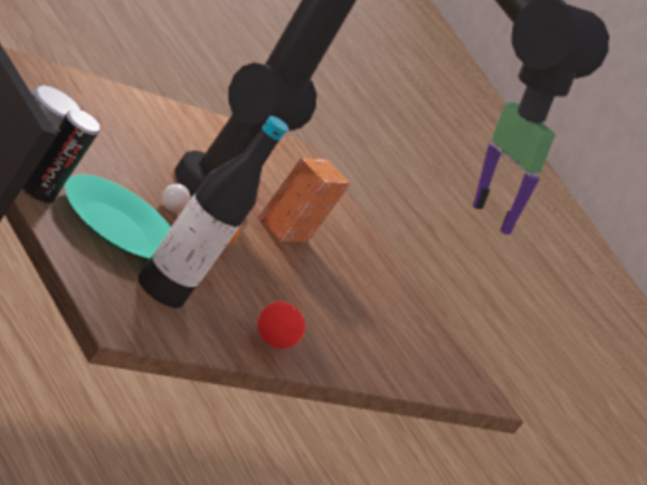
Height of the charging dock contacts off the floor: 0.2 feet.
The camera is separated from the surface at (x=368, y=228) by 10.5 feet.
